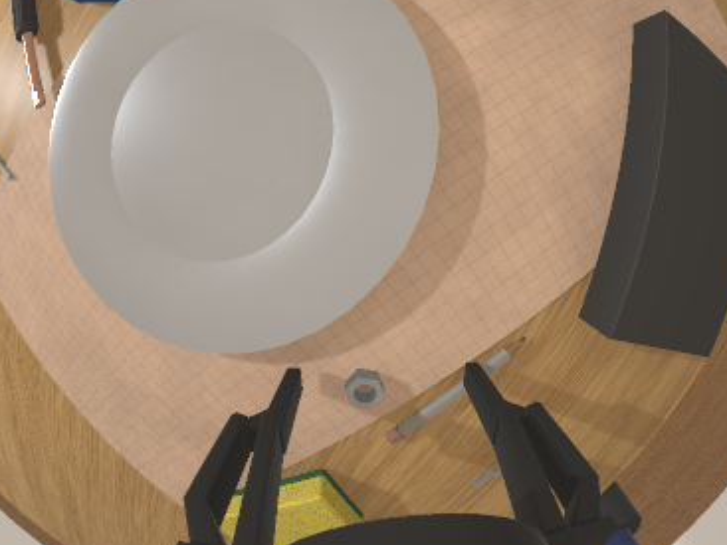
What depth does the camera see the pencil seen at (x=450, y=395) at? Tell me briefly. Depth: 186 millimetres.
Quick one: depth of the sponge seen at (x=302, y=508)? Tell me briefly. That's 184 millimetres.
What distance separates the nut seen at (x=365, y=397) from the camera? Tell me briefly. Maybe 187 millimetres.
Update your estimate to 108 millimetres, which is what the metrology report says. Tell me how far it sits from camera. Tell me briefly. The depth is 108 millimetres.
